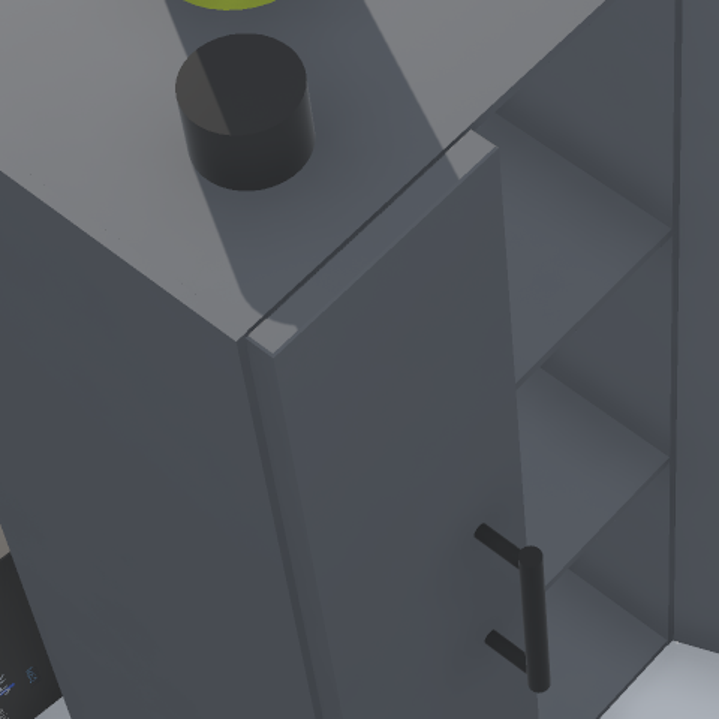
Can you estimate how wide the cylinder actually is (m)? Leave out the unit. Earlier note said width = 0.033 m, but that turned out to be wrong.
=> 0.047
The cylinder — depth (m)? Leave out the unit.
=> 1.063
